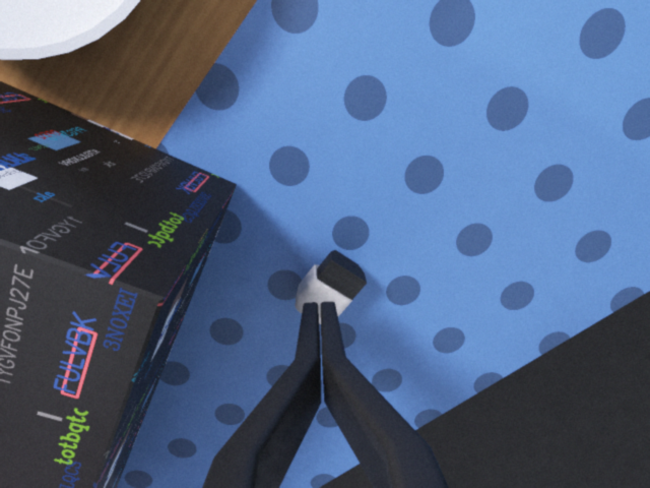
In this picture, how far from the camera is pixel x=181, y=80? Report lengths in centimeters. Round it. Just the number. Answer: 15
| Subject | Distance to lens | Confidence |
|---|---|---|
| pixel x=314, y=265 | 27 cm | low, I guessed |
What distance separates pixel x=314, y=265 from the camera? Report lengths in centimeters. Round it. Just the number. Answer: 18
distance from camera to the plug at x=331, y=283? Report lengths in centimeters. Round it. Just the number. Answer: 17
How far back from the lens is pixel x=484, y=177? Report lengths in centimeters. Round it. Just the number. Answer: 17
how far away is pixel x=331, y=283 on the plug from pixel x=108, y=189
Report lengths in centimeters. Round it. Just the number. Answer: 9
